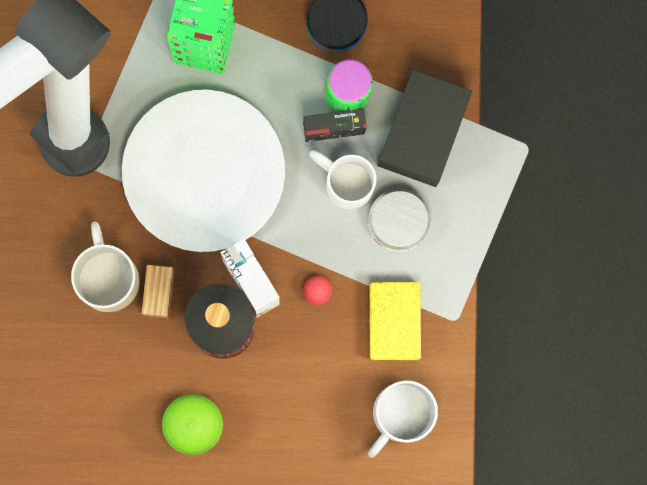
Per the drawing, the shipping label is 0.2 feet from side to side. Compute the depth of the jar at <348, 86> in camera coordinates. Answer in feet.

roughly 10.2 feet

